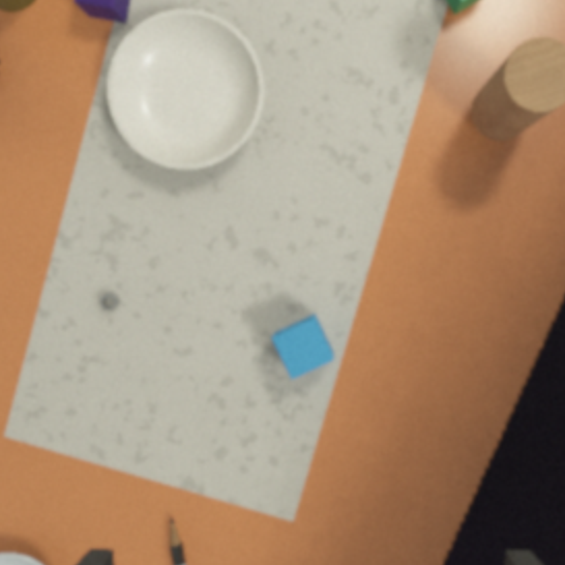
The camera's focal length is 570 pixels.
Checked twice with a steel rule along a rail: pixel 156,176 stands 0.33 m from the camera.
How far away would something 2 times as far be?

0.66 m

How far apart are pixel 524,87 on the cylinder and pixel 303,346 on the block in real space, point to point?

0.164 m

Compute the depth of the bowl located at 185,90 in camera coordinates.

0.323 m

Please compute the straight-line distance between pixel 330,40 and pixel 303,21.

0.018 m

